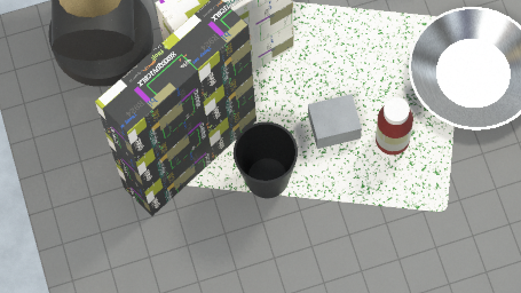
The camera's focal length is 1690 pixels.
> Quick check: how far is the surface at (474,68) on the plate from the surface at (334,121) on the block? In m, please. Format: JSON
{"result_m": 0.2}
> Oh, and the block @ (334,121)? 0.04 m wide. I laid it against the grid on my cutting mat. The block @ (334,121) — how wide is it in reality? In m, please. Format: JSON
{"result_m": 0.04}
